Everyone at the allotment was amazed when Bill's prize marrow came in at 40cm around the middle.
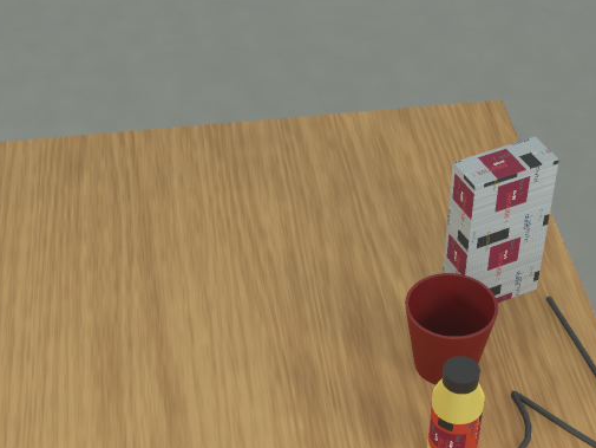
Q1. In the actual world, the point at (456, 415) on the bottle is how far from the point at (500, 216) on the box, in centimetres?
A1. ~21cm

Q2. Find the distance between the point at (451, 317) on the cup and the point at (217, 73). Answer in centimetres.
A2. ~172.1cm

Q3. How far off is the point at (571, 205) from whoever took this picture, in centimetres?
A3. ~237.1cm

